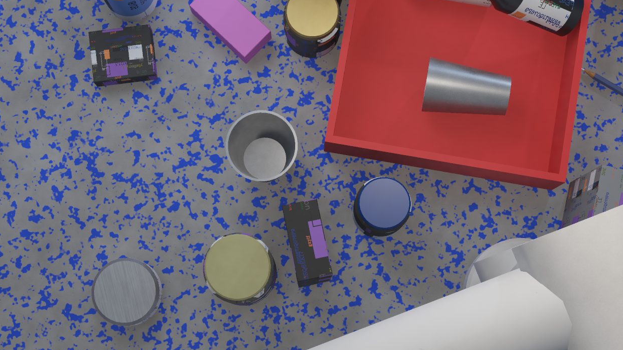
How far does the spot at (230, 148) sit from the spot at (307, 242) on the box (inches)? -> approximately 6.9 inches
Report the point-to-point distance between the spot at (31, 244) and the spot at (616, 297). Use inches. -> approximately 33 inches
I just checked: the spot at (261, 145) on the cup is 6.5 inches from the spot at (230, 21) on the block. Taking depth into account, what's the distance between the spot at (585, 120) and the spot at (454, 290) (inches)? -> approximately 11.1 inches
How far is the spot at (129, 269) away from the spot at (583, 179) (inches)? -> approximately 22.6 inches
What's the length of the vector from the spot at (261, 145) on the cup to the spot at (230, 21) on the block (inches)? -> 6.5 inches
